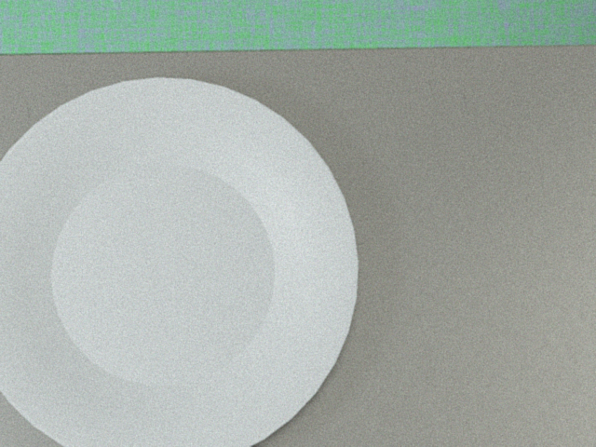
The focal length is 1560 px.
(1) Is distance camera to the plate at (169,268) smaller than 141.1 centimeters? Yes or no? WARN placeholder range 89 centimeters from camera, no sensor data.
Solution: yes
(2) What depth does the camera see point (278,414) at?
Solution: 100.6 centimeters
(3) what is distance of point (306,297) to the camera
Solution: 102.9 centimeters
